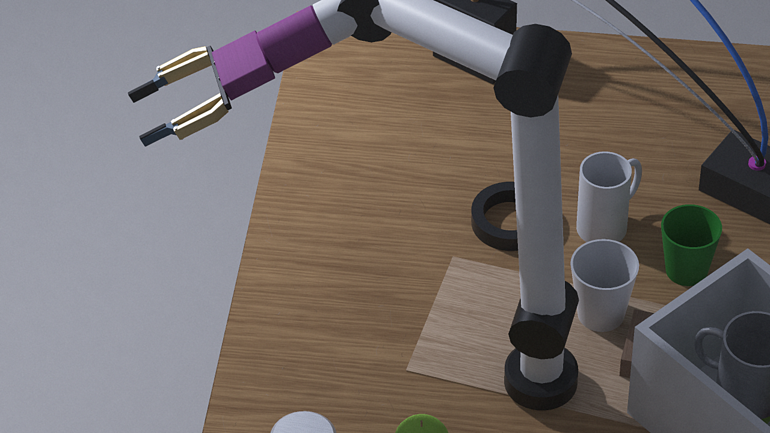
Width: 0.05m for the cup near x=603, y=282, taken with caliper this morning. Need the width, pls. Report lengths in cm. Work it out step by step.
Physical size ~ 5.0 cm (your figure)
So the width is 5.0 cm.
